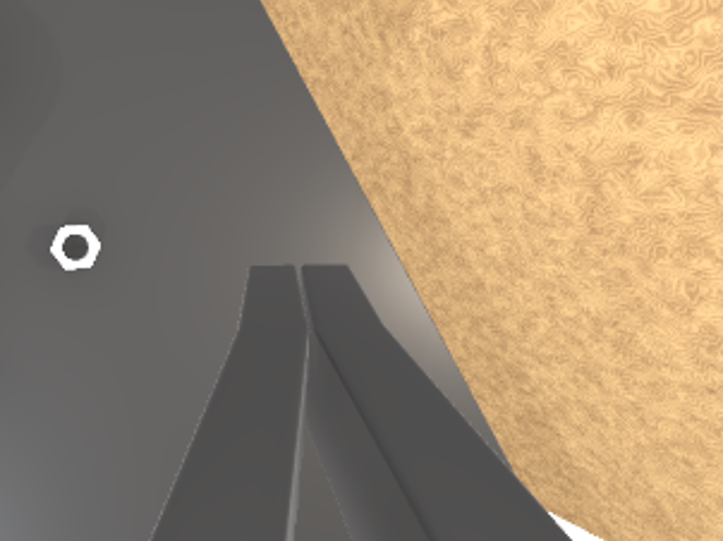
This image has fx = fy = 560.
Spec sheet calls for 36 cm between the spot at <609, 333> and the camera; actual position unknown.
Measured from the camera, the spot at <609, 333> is 69.8 cm away.
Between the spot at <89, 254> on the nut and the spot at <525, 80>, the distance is 46.2 cm.
